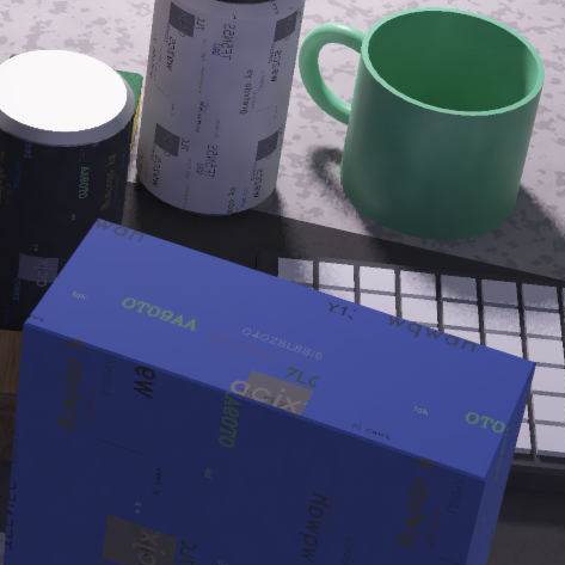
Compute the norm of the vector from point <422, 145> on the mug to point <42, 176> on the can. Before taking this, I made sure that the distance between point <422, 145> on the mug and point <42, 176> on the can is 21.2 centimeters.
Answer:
21.2 centimeters
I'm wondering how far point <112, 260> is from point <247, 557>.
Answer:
approximately 10.9 centimeters
